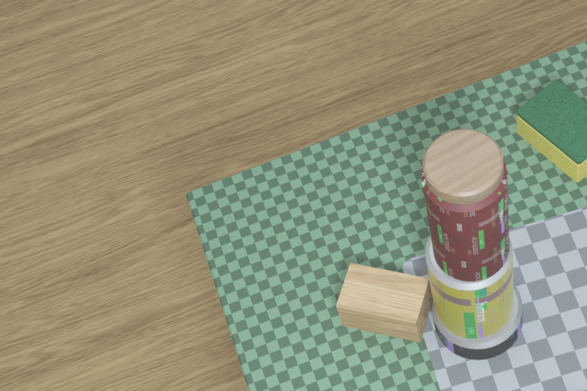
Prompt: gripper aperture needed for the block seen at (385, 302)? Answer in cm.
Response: 8.6

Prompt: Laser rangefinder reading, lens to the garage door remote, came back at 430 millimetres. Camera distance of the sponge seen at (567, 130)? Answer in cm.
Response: 102.1

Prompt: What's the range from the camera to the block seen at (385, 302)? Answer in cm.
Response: 94.1

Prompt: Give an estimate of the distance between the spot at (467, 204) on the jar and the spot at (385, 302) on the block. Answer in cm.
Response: 24.1

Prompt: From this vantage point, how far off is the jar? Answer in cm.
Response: 72.6

